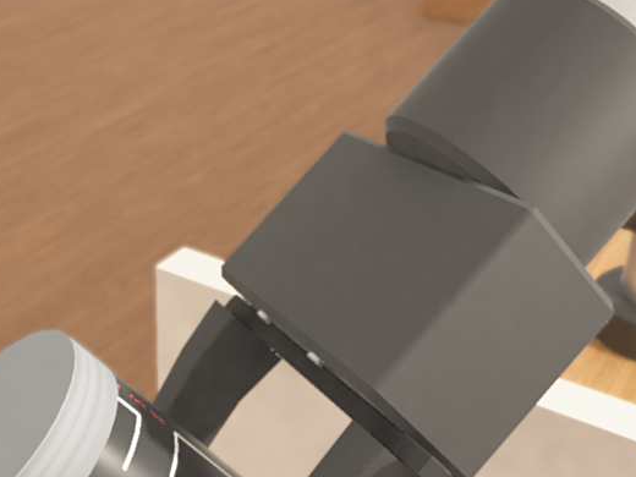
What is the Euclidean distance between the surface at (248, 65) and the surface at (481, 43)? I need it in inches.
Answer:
118.3 in
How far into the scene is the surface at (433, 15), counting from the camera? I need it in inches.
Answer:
147.4 in
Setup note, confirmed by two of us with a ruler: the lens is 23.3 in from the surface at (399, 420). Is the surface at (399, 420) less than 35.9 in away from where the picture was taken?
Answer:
Yes
